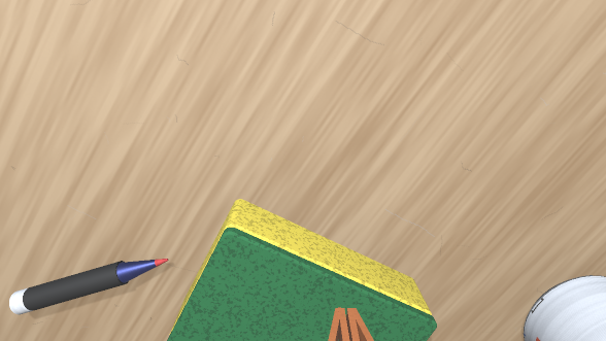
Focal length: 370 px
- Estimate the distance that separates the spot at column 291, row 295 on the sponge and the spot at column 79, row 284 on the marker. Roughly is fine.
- approx. 4 inches
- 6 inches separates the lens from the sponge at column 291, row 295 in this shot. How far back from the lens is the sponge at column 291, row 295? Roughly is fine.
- 6 inches
